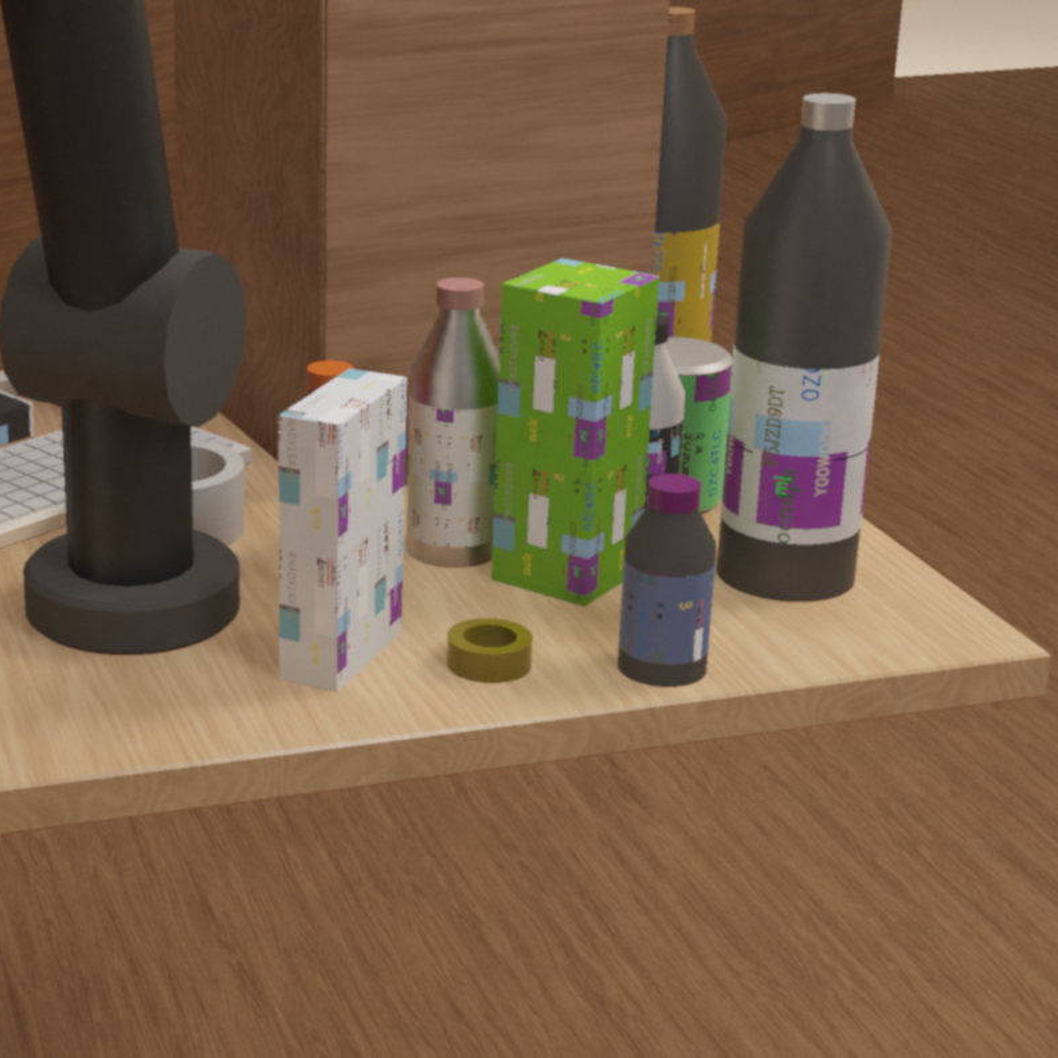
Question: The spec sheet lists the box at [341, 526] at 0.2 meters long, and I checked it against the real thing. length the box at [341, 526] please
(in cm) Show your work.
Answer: Real span = 20.0 cm, as given
No estimate is needed, so the answer is 20.0 cm.
